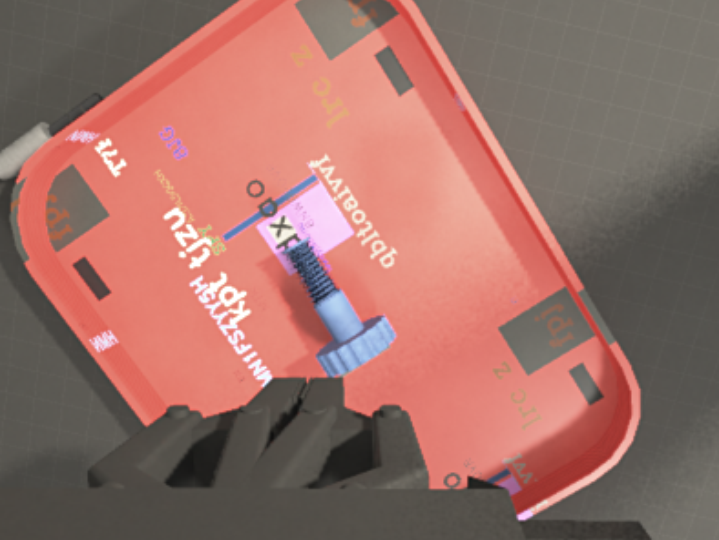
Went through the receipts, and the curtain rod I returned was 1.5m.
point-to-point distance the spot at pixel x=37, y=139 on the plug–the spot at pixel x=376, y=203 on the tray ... 0.16m
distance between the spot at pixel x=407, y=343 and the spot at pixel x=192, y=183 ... 0.132m
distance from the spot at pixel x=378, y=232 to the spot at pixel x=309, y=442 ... 0.204m
